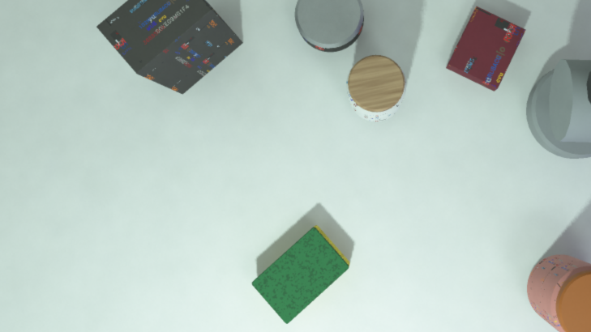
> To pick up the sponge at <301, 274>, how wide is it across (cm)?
6.4 centimeters
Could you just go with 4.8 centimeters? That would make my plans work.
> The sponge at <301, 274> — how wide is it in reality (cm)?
6.4 centimeters
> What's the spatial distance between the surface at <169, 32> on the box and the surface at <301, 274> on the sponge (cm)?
31.4 centimeters
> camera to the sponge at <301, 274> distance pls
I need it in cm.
76.5 centimeters
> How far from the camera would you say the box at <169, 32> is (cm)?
66.5 centimeters
